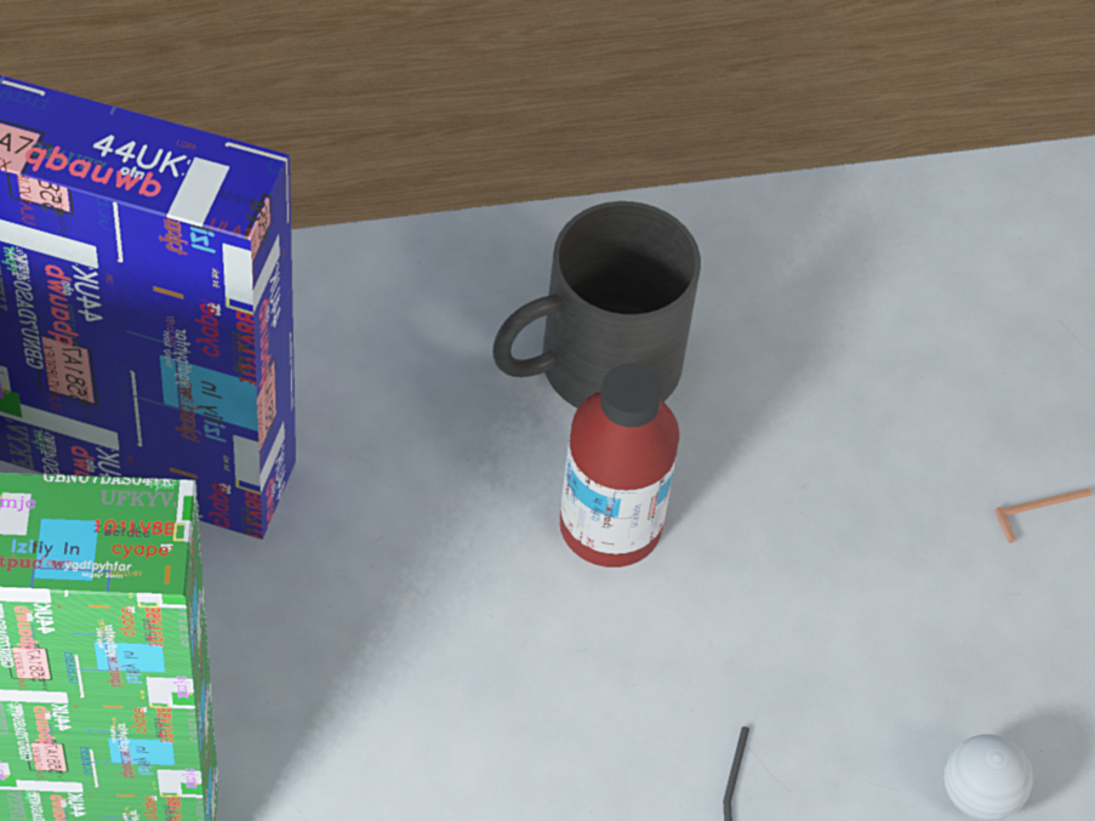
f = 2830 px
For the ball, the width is 0.04 metres.
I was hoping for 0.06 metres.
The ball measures 0.04 metres across.
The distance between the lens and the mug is 1.57 metres.
